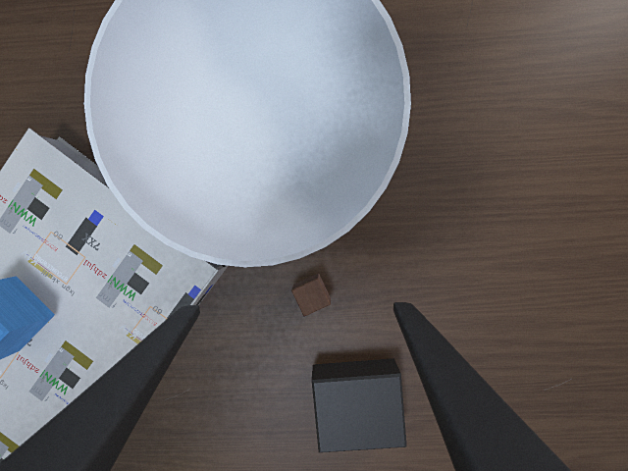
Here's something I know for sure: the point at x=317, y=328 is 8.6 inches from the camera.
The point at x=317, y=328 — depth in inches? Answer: 8.6
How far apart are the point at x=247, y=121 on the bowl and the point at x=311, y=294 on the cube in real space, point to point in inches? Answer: 4.4
